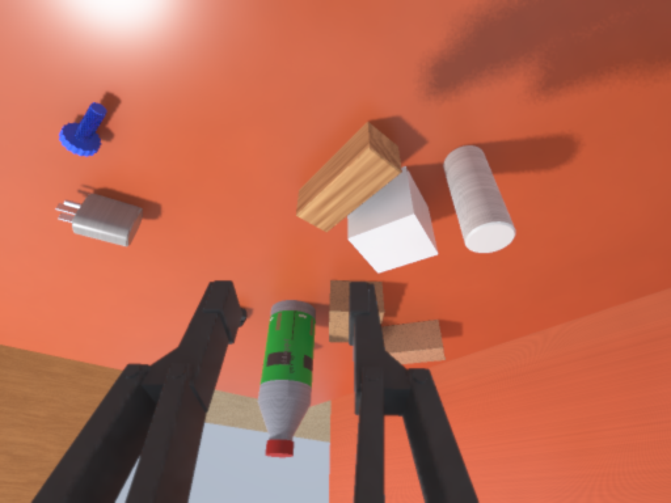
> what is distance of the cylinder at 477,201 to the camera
Its depth is about 22.4 cm.
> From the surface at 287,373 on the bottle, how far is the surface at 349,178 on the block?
My estimate is 24.7 cm.
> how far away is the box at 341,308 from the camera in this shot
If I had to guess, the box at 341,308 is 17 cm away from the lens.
Estimated at 38.6 cm.
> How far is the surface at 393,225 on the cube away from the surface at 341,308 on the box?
I get 16 cm.
